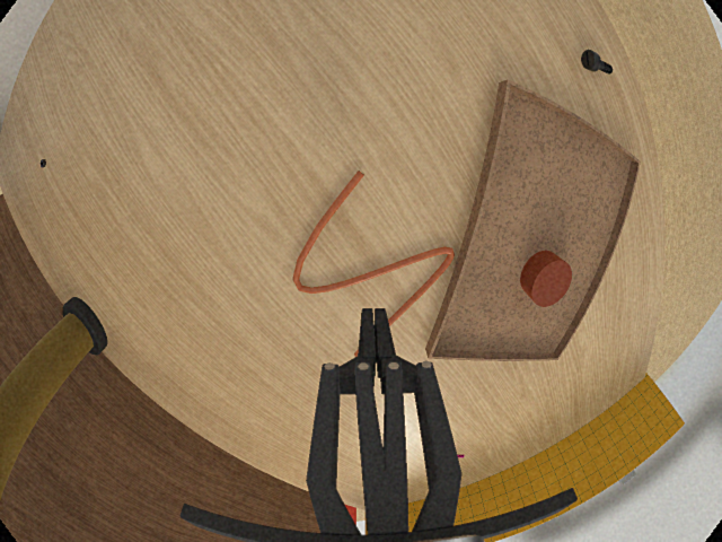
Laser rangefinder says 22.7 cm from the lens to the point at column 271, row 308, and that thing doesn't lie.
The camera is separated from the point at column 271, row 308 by 22.7 cm.
